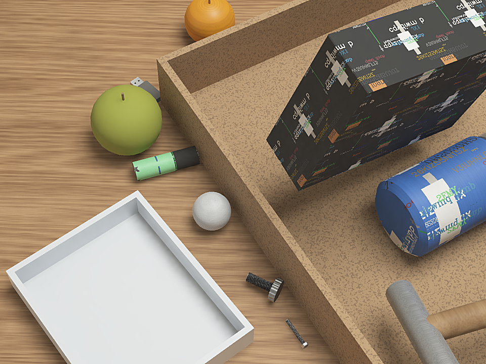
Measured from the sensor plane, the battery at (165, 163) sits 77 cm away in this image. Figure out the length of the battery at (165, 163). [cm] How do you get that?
Depth = 77.0 cm, as given
Edge pixels: (134, 171), (198, 154)
Apparent span = √((198 - 134)² + (171 - 154)²) = 66 px
Focal length ≈ 880 px
Actual span = depth · apparent span / focal length = 77.0 · 66 / 880 = 5.8 cm
